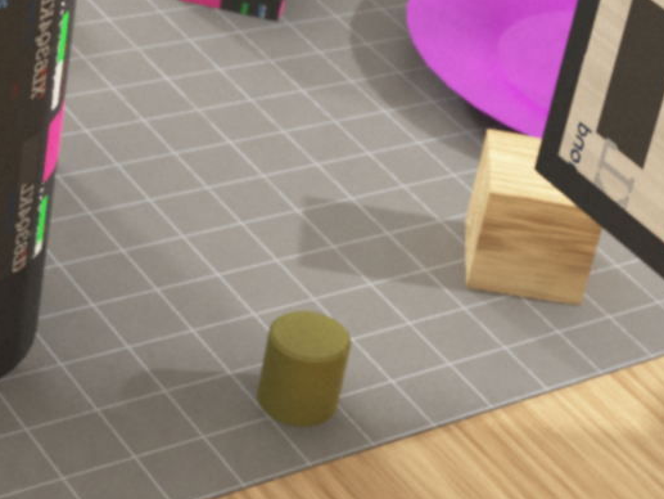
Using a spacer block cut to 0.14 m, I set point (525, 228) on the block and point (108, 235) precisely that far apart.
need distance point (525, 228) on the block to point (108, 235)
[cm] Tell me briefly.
The answer is 14 centimeters.
